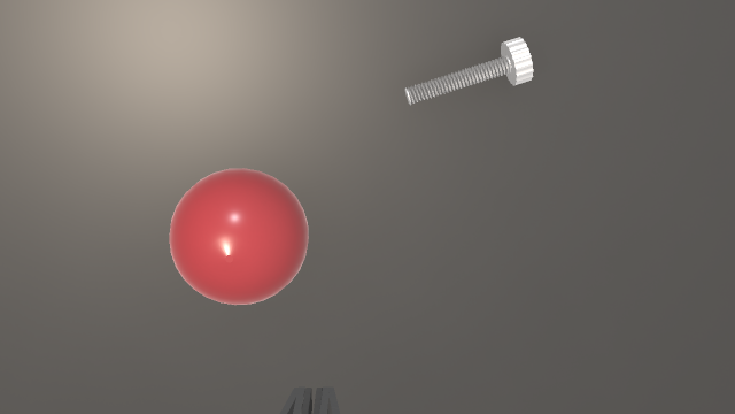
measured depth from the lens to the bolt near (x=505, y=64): 0.19 m
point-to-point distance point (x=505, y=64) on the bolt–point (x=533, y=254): 0.07 m
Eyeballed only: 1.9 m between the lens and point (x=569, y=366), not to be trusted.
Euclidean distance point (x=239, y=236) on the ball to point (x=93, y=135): 0.07 m
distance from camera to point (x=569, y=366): 0.23 m
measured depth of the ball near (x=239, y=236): 0.17 m
